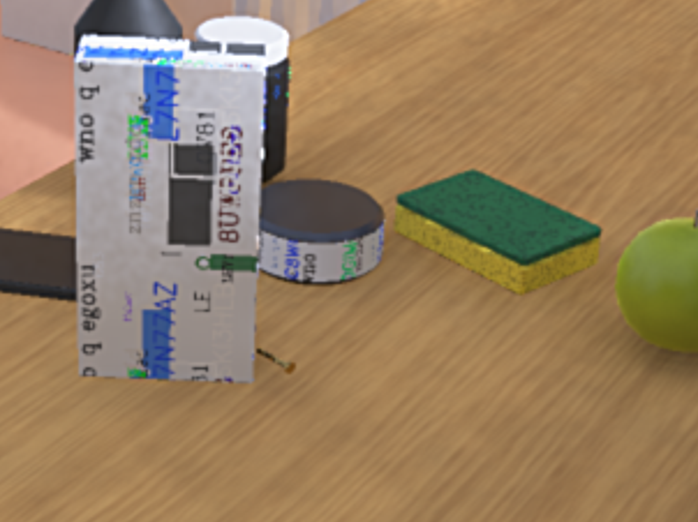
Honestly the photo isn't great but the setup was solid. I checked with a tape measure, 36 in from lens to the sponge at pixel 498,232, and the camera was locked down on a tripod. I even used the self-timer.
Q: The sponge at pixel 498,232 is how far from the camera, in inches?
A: 36
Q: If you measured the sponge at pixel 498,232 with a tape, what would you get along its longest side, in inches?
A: 3.8
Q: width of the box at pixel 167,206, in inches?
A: 3
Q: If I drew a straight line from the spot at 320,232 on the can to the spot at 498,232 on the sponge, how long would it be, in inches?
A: 3.6
